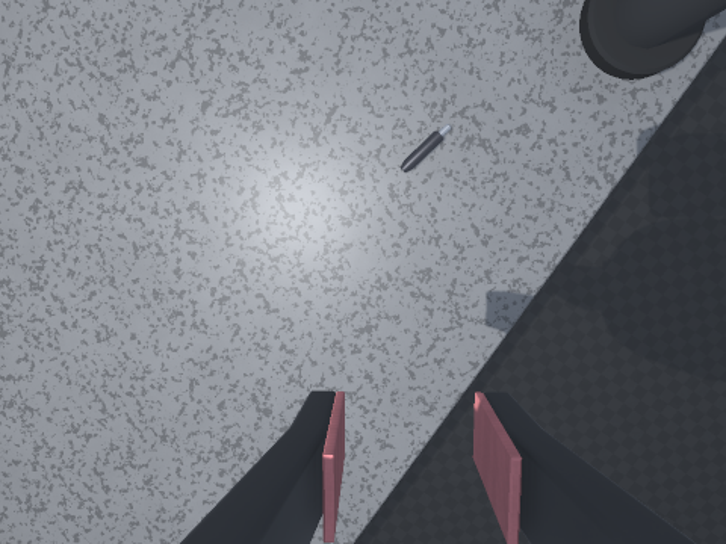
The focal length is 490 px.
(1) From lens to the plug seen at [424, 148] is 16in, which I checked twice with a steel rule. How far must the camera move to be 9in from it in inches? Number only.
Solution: 7
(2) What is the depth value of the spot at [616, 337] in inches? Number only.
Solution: 43
